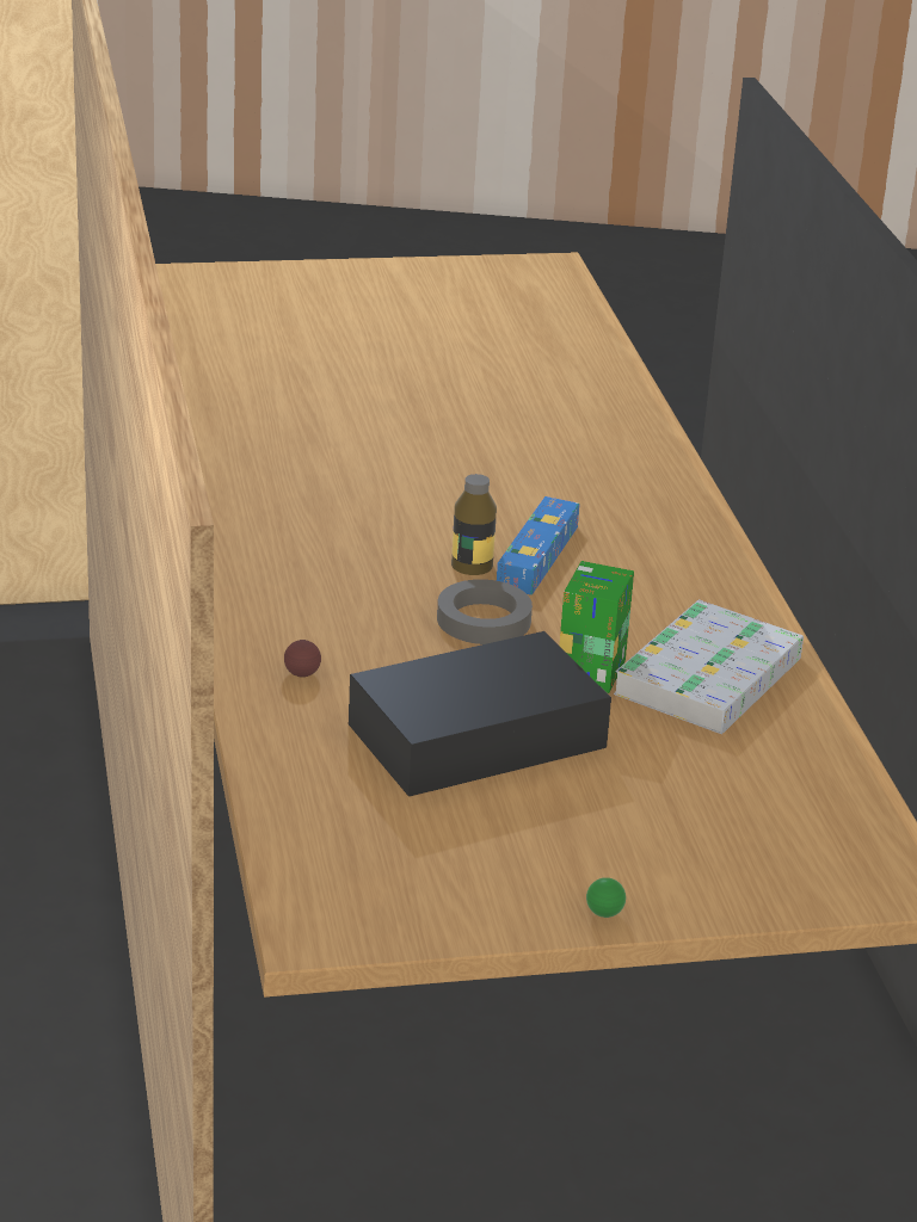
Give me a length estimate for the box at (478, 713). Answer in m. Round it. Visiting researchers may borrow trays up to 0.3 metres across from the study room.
0.3 metres
